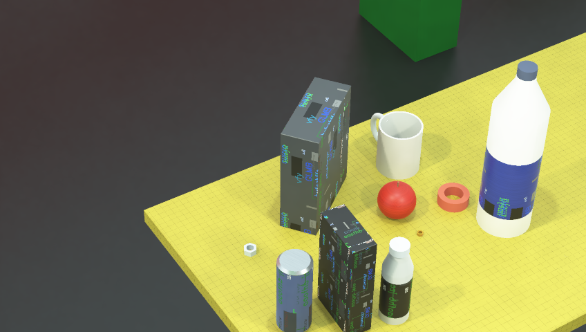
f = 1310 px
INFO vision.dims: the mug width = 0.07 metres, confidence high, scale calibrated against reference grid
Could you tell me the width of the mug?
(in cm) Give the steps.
Real span: about 7.0 cm (given)
So the width is 7.0 cm.
